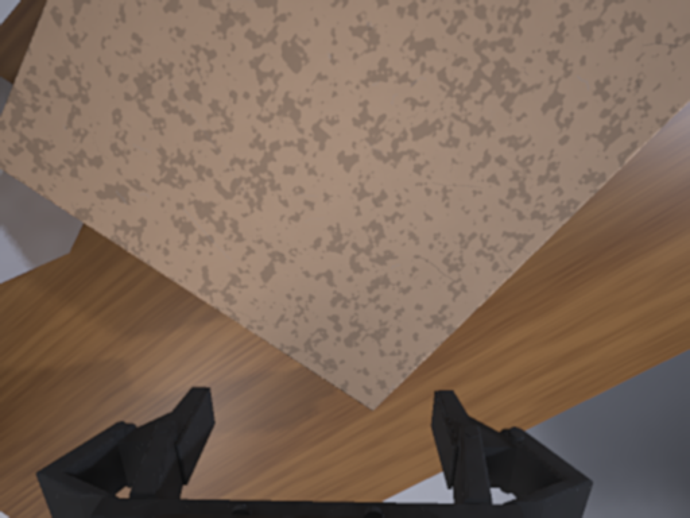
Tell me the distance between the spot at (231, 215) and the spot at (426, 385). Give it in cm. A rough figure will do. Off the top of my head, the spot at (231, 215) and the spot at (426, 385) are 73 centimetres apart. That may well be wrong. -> 15
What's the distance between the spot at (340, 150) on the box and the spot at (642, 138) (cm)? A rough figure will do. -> 6
